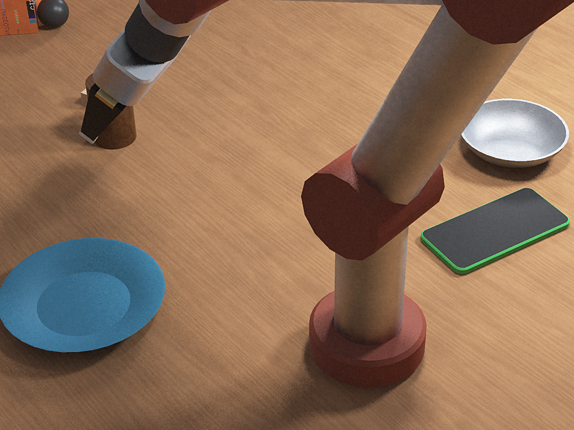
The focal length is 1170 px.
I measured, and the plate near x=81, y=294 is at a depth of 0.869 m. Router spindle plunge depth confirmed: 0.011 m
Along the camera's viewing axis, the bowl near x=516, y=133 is 1.02 m out.
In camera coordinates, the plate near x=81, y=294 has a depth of 0.869 m.
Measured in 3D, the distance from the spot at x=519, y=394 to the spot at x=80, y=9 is 0.65 m.
